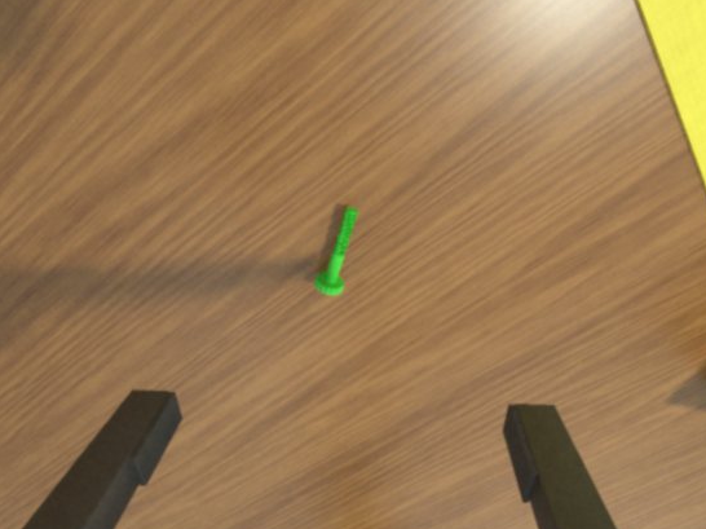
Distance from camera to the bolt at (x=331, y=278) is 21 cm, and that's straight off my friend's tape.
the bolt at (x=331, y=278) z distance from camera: 21 cm
